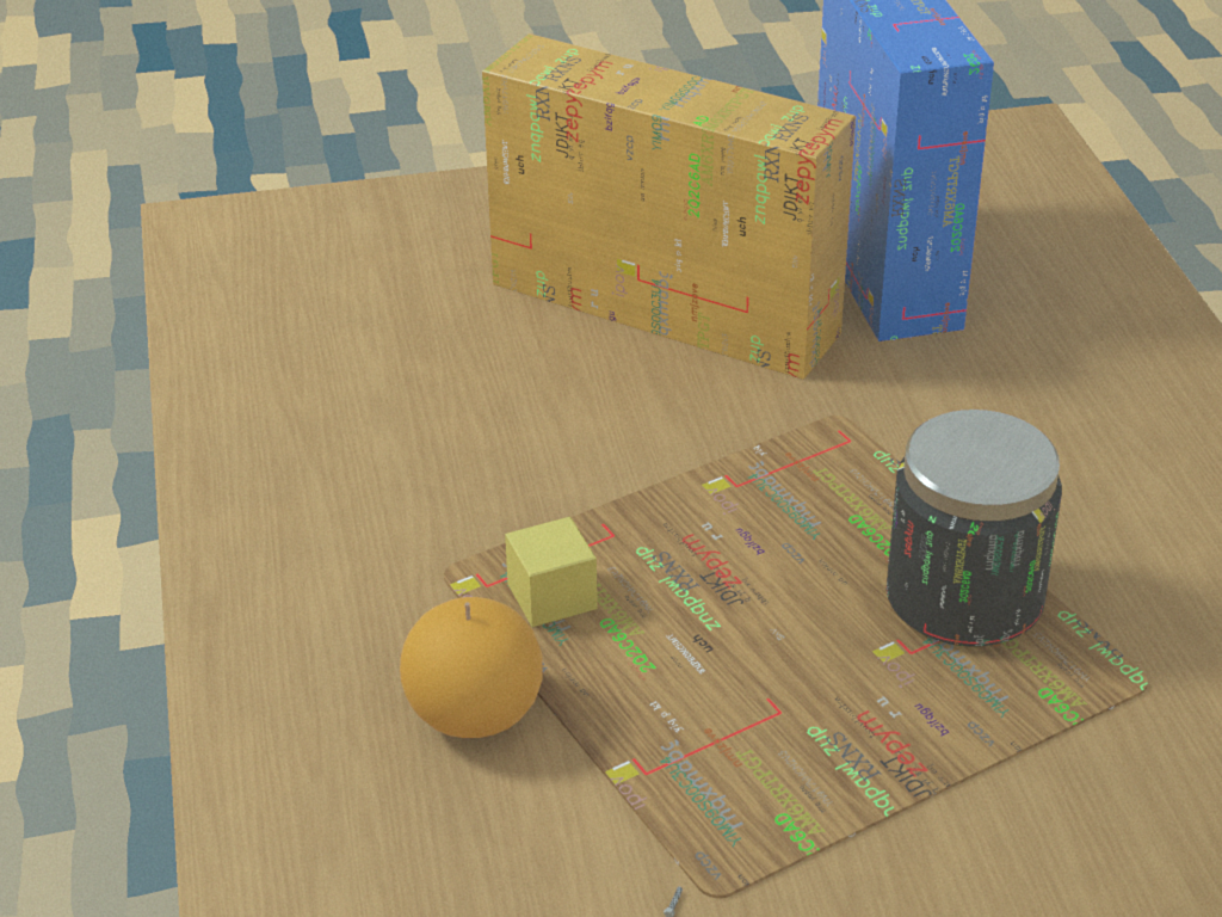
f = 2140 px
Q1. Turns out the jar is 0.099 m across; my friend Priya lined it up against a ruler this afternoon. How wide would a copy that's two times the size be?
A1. 0.198 m

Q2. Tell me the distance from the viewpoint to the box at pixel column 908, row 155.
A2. 1.53 m

